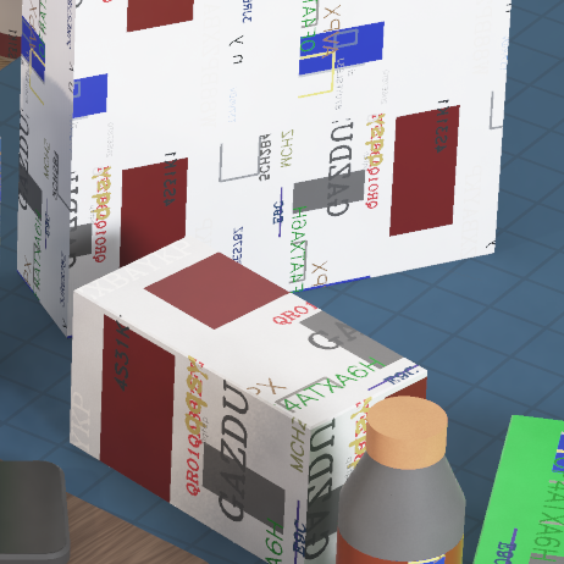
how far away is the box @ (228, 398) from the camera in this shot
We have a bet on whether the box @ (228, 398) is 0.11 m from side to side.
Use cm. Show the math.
Physical span ≈ 9.6 cm
Edges: (164, 499), (284, 289)
Span in pixels = √((284 − 164)² + (499 − 289)²) = 242 px
Focal length ≈ 6760 px
Distance from the camera = focal length × physical span / span in pixels = 6760 × 9.6 / 242 = 268.2 cm
